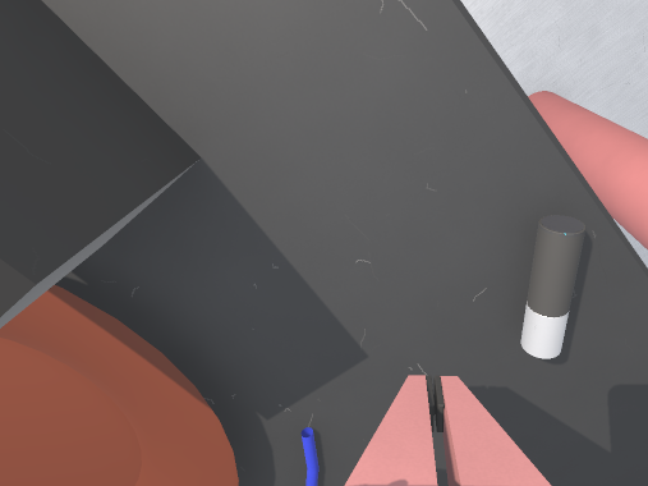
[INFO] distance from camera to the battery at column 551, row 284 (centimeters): 13
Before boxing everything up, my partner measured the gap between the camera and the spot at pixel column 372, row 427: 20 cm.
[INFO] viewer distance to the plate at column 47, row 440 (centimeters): 22
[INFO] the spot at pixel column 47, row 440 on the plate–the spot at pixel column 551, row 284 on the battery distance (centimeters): 22
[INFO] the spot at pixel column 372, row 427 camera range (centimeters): 20
